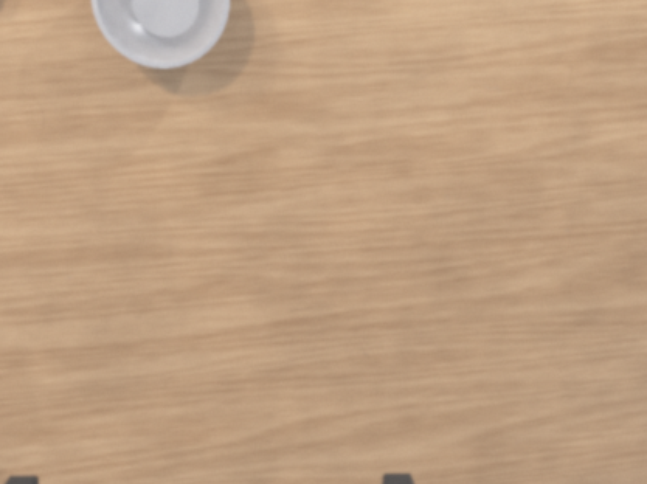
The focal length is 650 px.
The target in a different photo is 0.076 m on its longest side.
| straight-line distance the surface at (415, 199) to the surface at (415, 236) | 0.028 m. |
